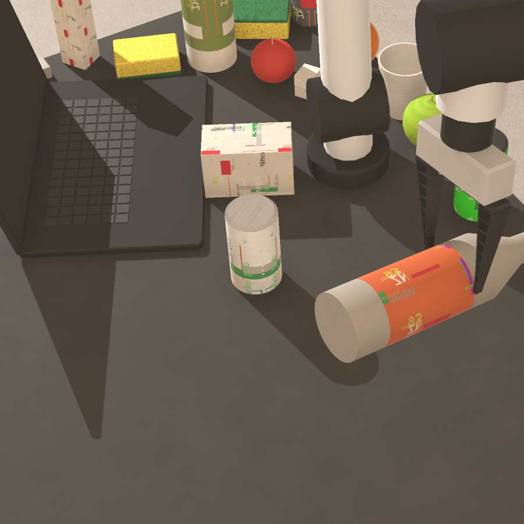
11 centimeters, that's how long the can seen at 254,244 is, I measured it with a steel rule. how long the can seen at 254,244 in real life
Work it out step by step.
Physical size = 11.0 cm (given)
There's nothing to calculate: the length is 11.0 cm.
